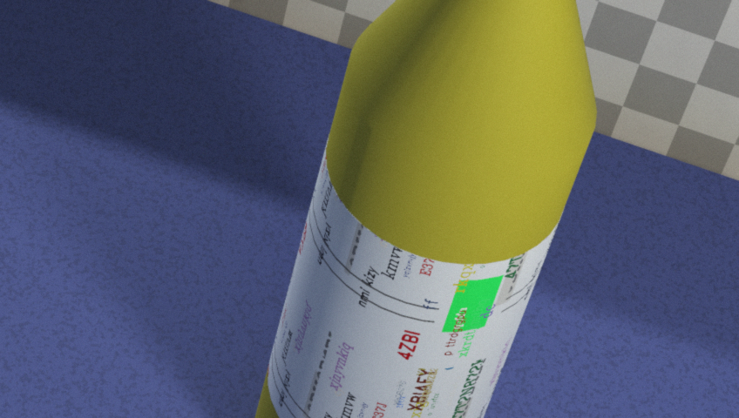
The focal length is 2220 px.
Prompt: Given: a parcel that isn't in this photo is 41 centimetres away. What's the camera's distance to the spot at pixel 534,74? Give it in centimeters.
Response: 62.5 centimetres.

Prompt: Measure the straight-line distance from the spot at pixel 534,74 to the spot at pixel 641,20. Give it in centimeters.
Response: 30.9 centimetres.

